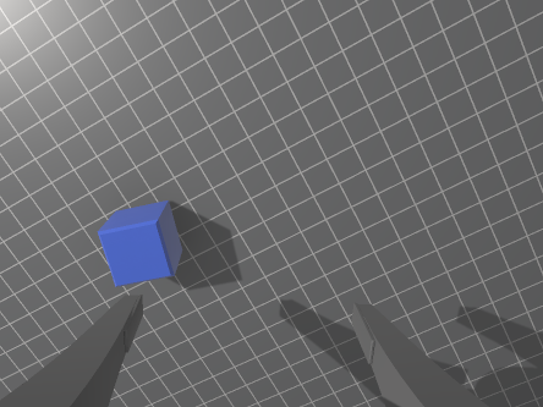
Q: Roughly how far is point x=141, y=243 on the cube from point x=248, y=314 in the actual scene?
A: My estimate is 9.4 centimetres.
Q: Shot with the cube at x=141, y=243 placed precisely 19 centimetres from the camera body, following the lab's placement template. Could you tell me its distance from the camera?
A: 19 centimetres, going by the figure you gave.
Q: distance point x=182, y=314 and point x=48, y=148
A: 13.4 centimetres
